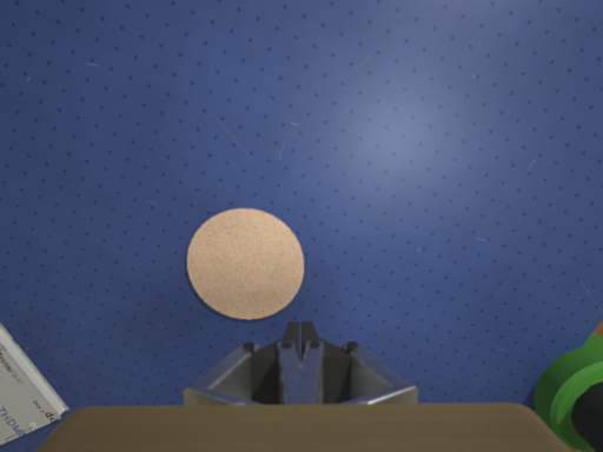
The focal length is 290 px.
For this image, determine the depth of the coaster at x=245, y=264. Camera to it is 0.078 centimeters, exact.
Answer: 0.078 centimeters can't be right. It looks like about 22.4 centimeters.
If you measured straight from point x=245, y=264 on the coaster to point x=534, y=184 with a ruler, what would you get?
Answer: 22.1 centimeters
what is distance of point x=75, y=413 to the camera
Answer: 7.3 centimeters
